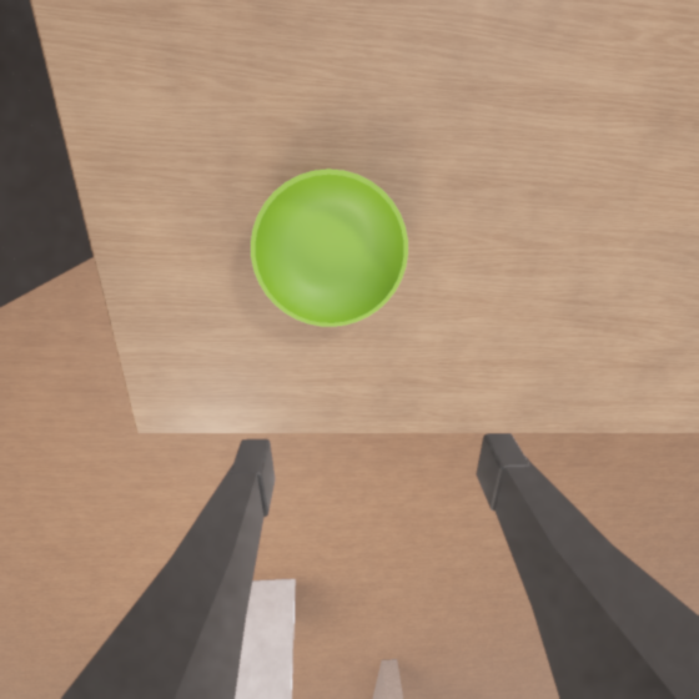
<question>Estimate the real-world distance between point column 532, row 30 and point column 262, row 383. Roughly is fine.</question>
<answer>33 cm</answer>
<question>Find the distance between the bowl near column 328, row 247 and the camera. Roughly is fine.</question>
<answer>30 cm</answer>
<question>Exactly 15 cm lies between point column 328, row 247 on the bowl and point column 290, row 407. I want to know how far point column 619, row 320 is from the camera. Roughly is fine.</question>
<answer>33 cm</answer>
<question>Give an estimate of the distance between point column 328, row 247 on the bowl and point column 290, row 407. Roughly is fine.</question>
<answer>15 cm</answer>
